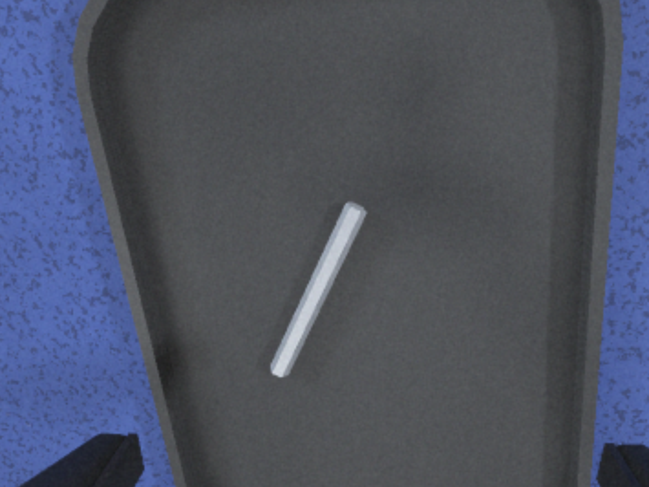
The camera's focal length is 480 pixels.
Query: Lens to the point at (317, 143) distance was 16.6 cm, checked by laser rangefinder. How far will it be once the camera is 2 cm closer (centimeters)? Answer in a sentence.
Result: That comes to 14.6 cm.
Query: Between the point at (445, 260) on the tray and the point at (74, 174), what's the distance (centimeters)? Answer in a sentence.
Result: It comes to 14.2 cm.
